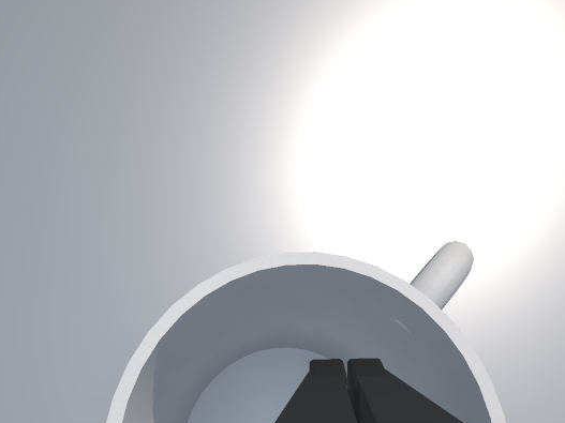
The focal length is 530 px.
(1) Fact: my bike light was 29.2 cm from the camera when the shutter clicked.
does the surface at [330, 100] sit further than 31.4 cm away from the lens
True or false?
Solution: False.
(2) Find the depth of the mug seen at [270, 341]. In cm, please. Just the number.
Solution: 19.6
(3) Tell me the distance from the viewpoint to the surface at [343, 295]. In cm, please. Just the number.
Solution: 13.7
